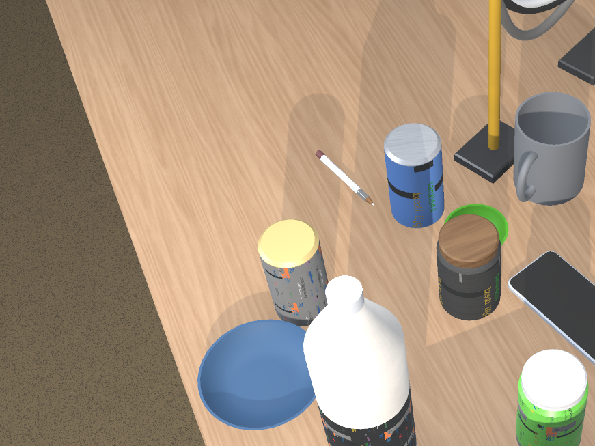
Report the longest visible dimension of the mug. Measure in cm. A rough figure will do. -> 14
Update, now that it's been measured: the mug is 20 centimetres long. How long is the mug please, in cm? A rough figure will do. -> 20
